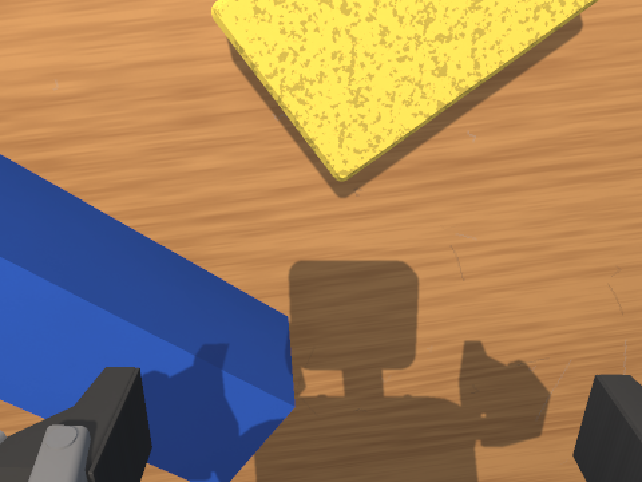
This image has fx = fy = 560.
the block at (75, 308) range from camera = 0.18 m.
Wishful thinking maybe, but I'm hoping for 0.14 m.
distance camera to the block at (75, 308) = 0.18 m.
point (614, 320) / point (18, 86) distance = 0.28 m.
